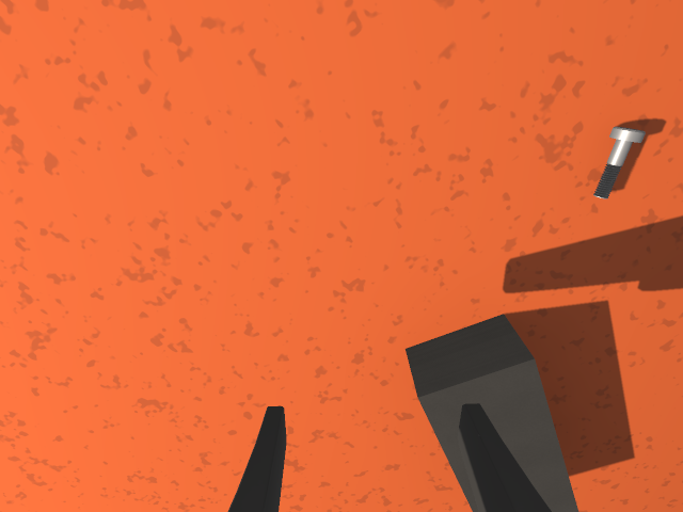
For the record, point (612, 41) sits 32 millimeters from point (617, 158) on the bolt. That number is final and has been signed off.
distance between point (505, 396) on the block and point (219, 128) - 124 millimeters
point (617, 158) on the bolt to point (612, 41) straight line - 32 millimeters
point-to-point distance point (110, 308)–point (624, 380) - 203 millimeters
